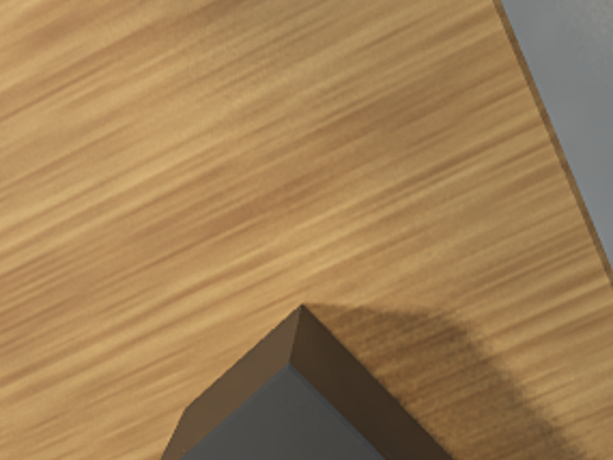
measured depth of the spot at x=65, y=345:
9in.
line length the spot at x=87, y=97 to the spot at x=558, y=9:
29in.
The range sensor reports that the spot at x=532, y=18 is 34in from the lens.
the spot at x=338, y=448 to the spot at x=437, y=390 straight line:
2in.
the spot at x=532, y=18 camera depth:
34in.
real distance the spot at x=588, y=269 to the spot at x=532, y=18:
28in.
